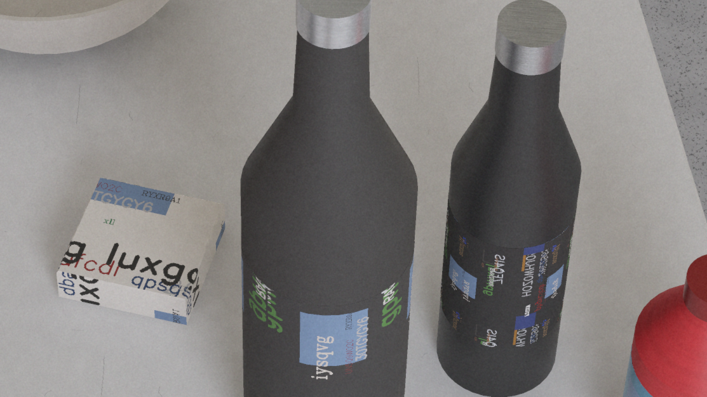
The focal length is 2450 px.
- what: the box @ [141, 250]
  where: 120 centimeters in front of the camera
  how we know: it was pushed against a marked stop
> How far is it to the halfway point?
60 centimeters.
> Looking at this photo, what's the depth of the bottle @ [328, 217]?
99 centimeters.
